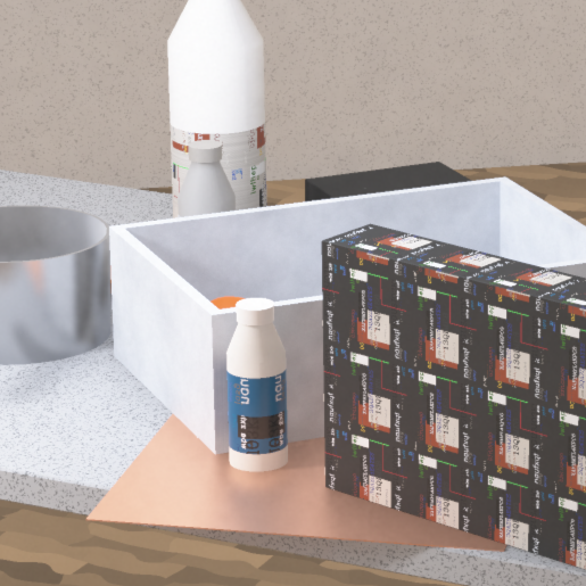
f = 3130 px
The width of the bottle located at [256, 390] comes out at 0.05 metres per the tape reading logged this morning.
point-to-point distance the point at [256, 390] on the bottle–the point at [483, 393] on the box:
0.25 metres
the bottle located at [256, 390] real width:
0.05 metres
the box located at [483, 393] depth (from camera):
2.57 metres
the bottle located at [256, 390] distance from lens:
2.71 metres
